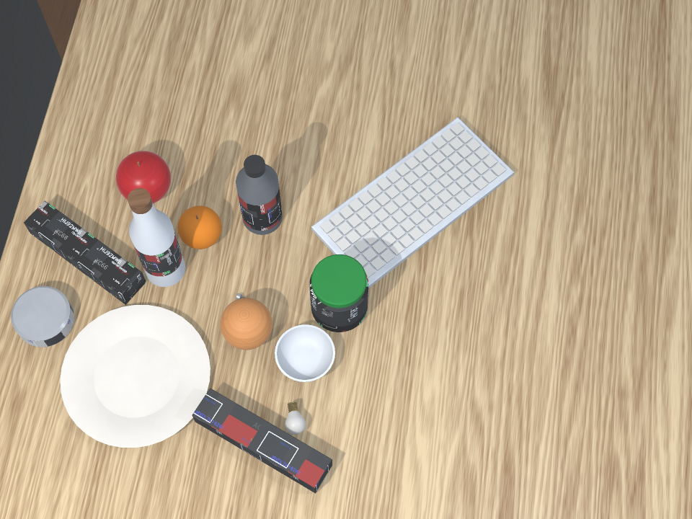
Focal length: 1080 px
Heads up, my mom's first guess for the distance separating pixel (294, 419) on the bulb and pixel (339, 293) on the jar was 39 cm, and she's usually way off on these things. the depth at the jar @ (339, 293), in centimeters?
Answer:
around 150 cm
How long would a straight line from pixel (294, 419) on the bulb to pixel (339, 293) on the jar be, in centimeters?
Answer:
around 19 cm
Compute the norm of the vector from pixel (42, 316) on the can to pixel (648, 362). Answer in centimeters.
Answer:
around 88 cm
